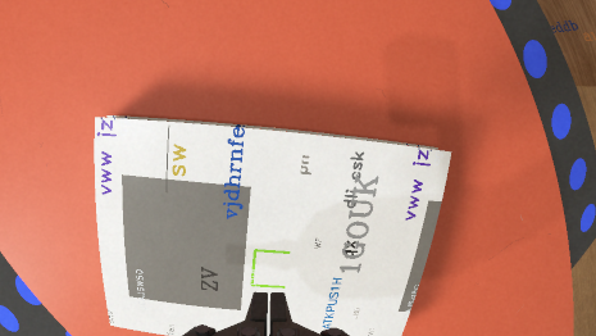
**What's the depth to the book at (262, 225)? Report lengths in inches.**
approx. 6.5in

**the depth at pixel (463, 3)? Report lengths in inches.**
approx. 6.7in

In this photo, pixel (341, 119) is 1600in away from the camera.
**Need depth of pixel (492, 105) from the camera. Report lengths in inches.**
approx. 7.4in

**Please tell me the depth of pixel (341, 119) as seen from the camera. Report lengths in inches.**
About 6.9in, going by the photo. Is 1600in a typo?

